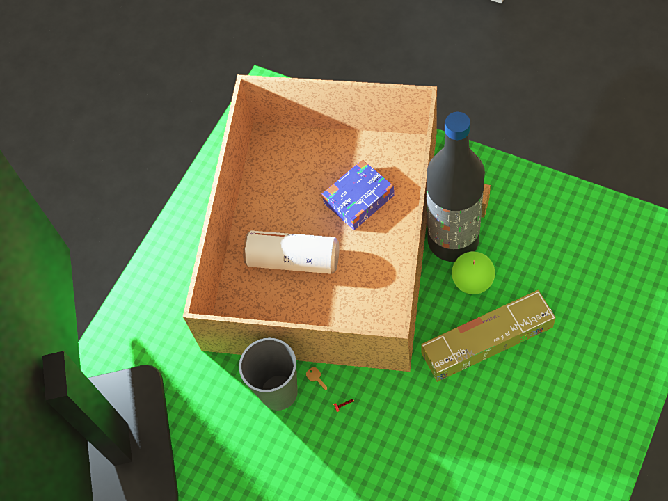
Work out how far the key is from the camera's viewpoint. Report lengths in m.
It's roughly 1.39 m from the lens.
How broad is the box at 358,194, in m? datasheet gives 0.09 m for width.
0.09 m
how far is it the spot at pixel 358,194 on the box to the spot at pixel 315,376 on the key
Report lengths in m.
I get 0.28 m.
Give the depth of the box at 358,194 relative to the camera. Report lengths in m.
It's 1.48 m away.
